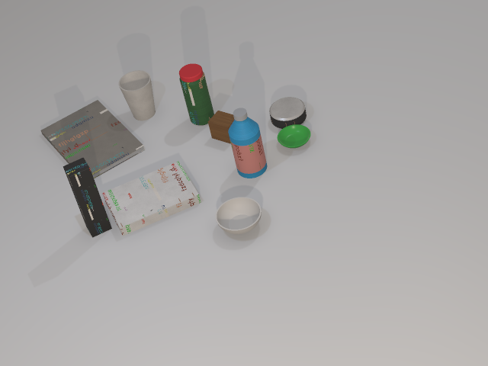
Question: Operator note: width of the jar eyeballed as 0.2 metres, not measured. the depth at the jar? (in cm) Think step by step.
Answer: Physical size ~ 5.7 cm
Edges: (184, 97), (208, 91)
Apparent size = sqrt((208 - 184)**2 + (97 - 91)**2) = 25 px
Focal length ~ 1080 px
Depth = focal length * physical size / apparent size = 1080 * 5.7 / 25 = 246.2 cm
